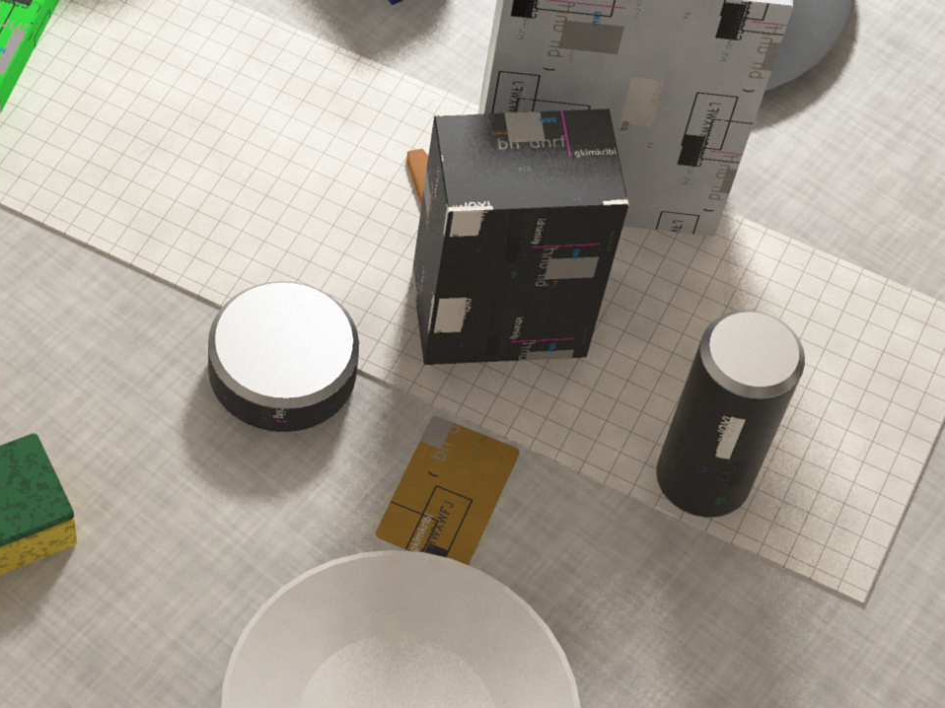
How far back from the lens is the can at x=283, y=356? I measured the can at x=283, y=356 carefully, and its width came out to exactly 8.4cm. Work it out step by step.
Physical span: about 8.4 cm (given)
Opposite edges: (208, 356), (358, 356)
Span in pixels = 358 - 208 = 150 px
Focal length: about 2130 px
Depth = focal length * physical span / span in pixels = 2130 * 8.4 / 150 = 119.3 cm
